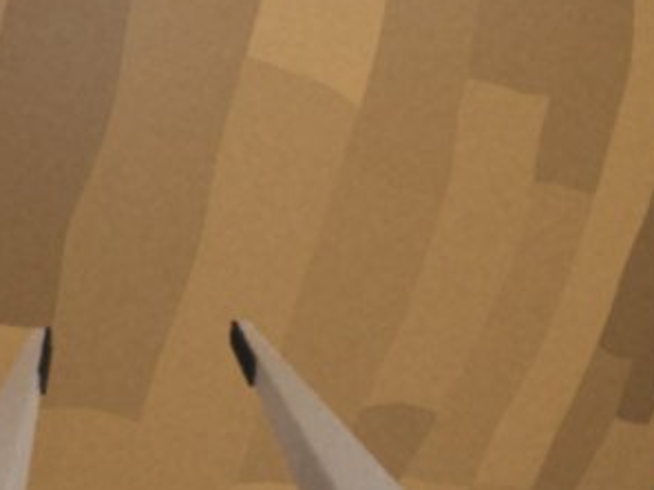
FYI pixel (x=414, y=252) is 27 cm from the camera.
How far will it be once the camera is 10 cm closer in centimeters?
17
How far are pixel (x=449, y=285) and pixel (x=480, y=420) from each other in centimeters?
8.4
